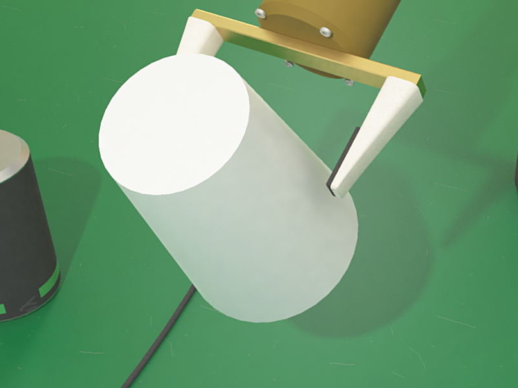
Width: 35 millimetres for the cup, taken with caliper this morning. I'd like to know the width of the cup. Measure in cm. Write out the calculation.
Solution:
Real span = 3.5 cm (as stated)
Answer: 3.5 cm
